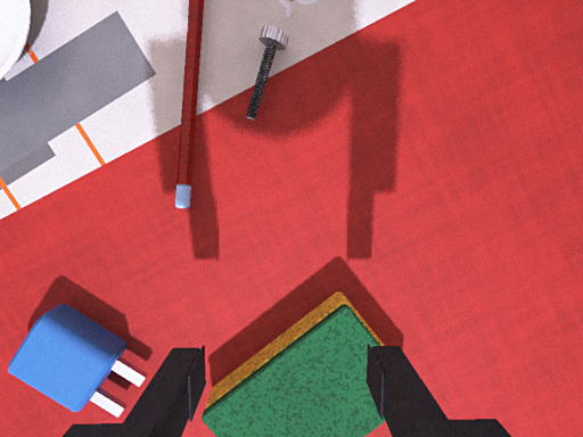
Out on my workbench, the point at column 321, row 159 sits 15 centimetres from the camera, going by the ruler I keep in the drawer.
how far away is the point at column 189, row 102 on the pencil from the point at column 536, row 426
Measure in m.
~0.214 meters
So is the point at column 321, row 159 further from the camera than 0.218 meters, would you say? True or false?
false
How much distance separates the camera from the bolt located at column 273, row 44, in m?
~0.137 meters
